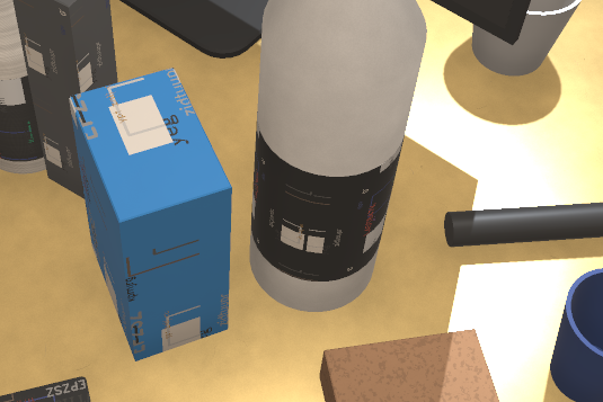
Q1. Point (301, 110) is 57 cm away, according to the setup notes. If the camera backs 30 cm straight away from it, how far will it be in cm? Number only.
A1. 87

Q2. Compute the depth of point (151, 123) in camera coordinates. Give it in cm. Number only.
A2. 61.1

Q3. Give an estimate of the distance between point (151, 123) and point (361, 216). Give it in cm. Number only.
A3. 13.9

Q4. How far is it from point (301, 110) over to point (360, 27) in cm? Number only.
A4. 6.1

